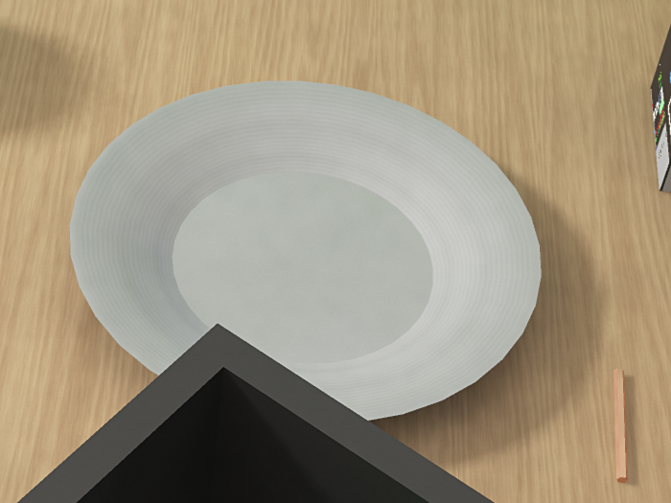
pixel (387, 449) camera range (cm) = 35
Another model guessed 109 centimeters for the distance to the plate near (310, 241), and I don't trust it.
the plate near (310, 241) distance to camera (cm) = 62
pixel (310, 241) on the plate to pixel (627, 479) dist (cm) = 14
